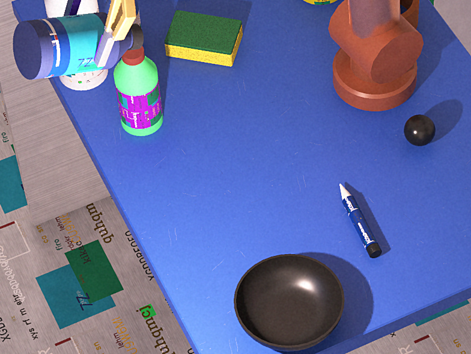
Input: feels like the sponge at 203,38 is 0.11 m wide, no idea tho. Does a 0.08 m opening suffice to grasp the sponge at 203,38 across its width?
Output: yep
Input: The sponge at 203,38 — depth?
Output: approximately 2.36 m
